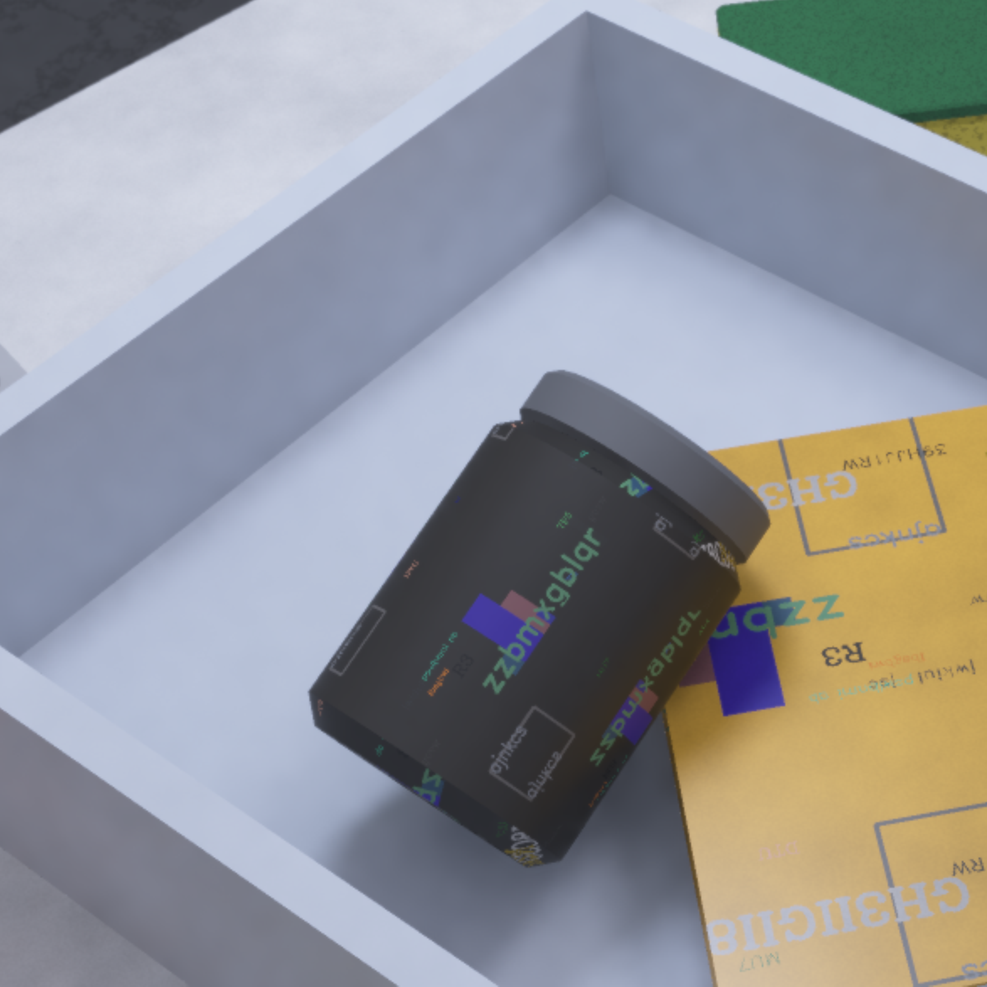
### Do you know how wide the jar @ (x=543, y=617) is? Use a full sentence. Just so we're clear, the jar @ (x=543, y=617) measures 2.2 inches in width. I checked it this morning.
The width across the jar @ (x=543, y=617) works out to 2.2 inches.

